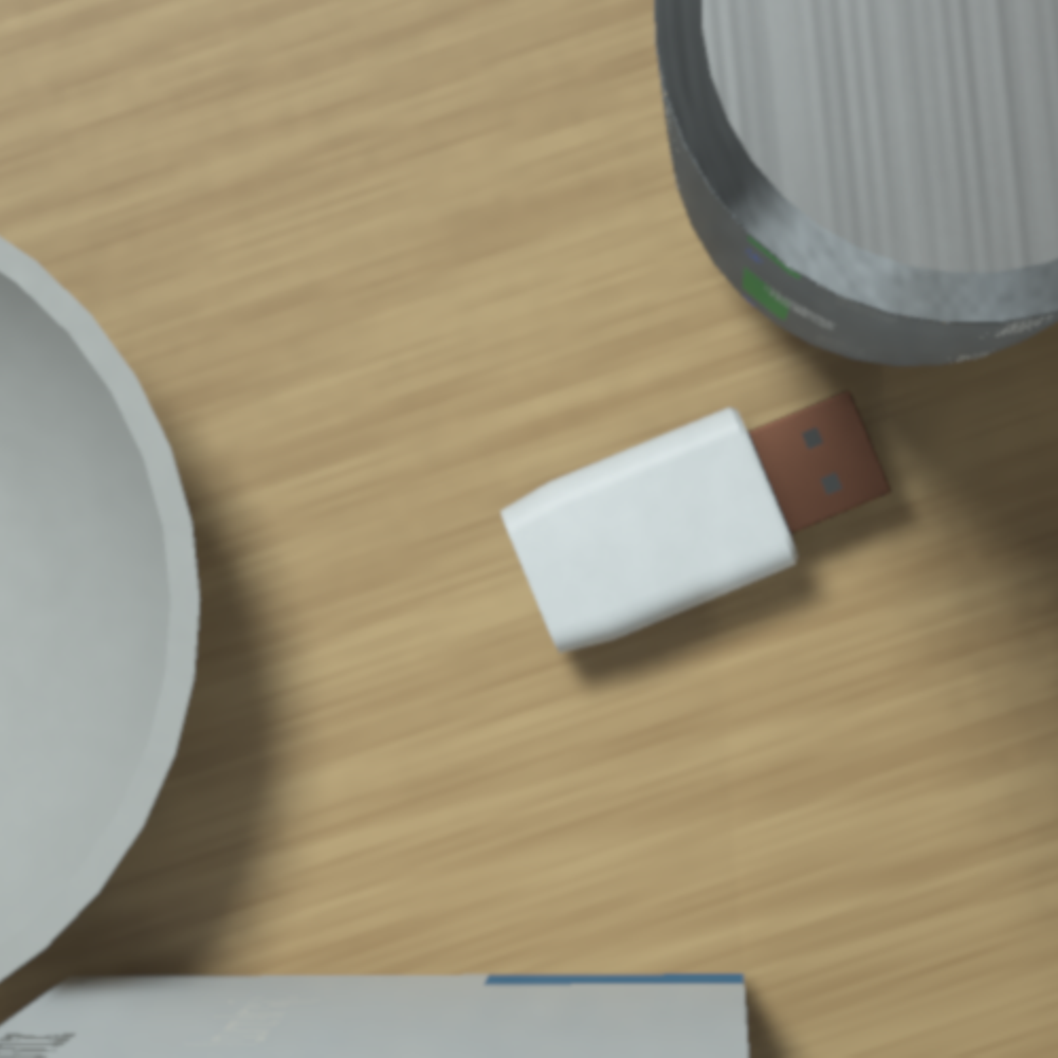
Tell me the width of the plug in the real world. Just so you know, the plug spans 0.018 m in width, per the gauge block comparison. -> Using the given value, 0.018 m.
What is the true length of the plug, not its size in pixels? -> It's 0.04 m long.
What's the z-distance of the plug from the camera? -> It's 0.559 m away.
